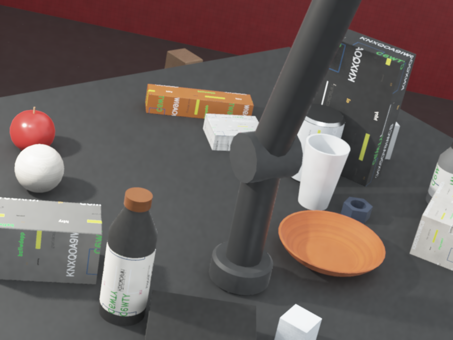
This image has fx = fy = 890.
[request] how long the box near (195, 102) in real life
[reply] 7.3 inches
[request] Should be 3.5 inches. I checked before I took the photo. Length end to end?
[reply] 3.5 inches
